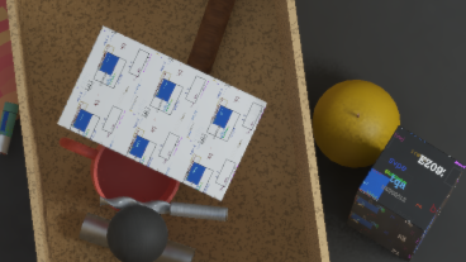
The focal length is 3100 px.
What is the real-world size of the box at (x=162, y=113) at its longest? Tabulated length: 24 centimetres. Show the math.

Physical span ≈ 24.0 cm (your figure)
There's nothing to calculate: the length is 24.0 cm.
